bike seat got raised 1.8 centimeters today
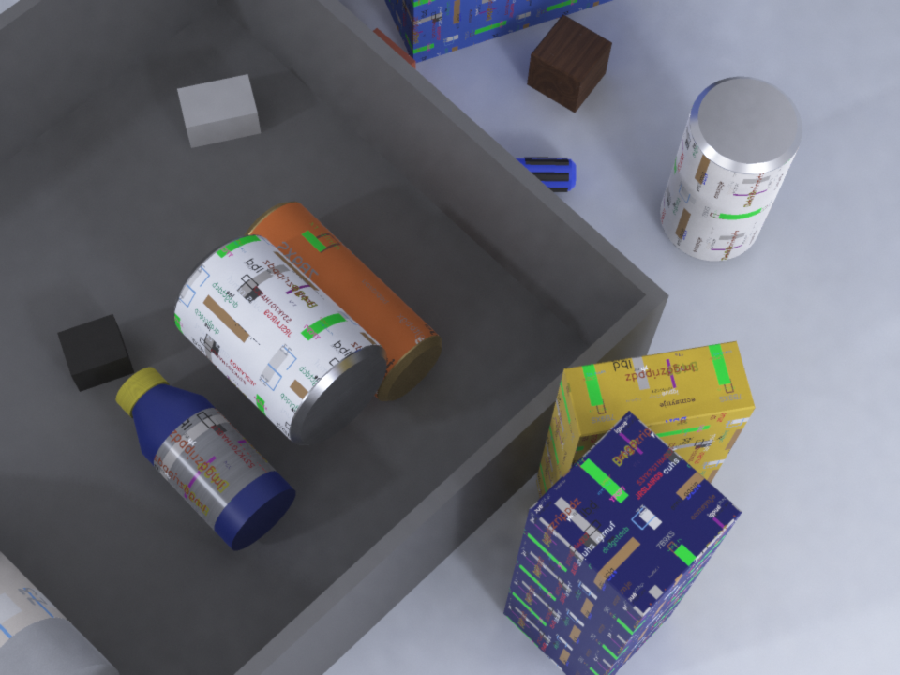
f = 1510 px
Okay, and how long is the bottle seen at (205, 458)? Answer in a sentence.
It's 12.2 centimeters long.
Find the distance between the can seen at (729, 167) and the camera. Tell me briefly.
Close to 86.8 centimeters.
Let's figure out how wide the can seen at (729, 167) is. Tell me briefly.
6.4 centimeters or so.
